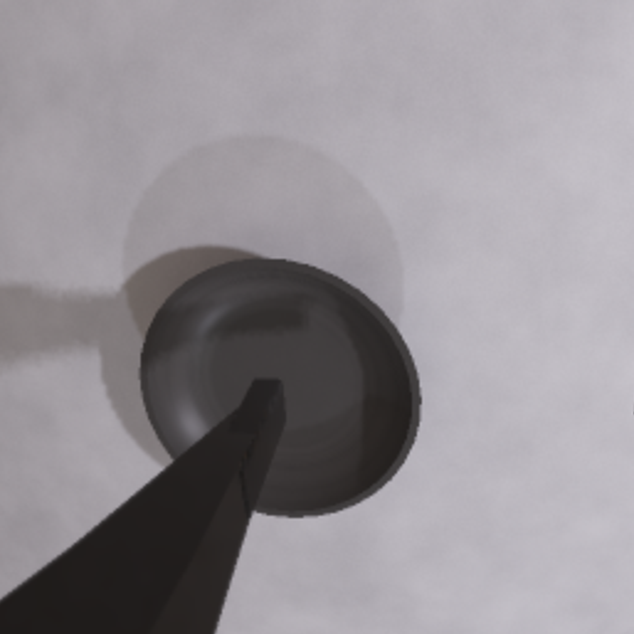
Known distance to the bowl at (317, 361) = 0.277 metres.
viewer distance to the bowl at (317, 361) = 0.277 metres
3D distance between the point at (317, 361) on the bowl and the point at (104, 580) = 0.188 metres
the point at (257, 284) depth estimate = 0.263 metres
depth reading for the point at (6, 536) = 0.357 metres
